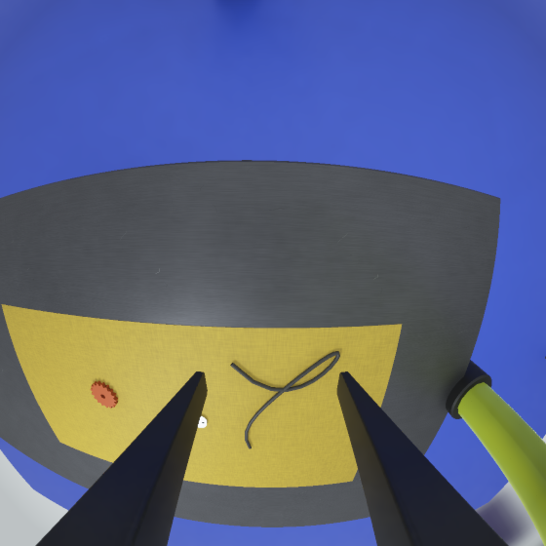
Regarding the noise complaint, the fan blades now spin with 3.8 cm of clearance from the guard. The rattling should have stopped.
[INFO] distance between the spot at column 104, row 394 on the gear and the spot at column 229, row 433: 19 cm
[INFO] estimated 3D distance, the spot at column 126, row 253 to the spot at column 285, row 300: 18 cm
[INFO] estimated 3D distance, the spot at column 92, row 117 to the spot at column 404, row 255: 138 cm
